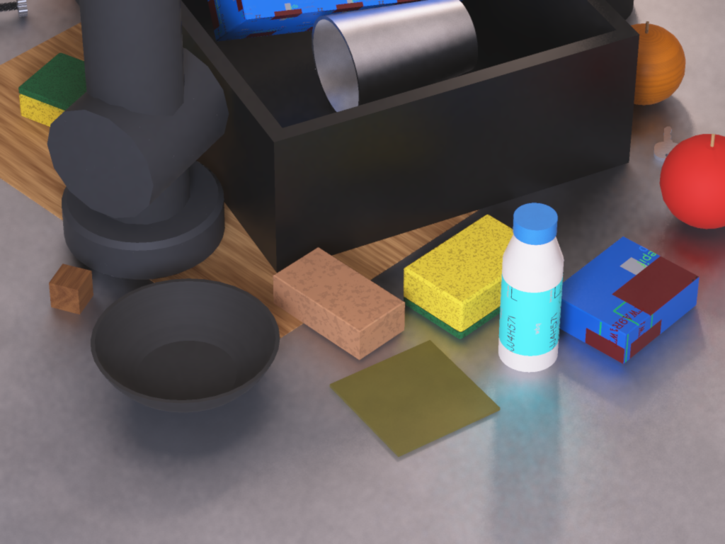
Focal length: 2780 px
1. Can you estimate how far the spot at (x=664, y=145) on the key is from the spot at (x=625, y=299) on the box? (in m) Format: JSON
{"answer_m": 0.22}
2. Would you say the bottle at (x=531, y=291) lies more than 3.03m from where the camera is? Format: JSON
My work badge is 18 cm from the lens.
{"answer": false}
